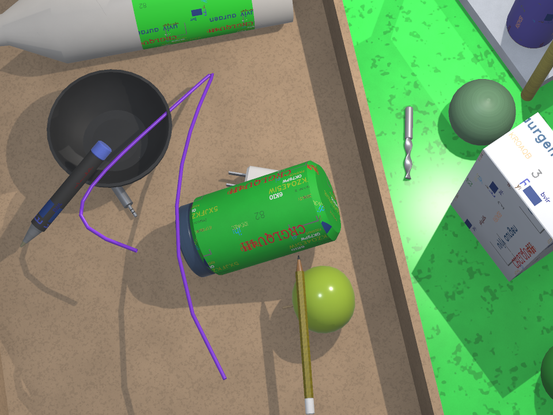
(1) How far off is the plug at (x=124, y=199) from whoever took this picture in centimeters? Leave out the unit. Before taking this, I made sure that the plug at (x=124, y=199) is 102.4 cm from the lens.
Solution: 102.4
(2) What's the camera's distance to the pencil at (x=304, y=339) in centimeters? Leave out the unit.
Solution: 93.5
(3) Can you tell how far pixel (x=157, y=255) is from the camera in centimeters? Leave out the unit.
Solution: 101.9
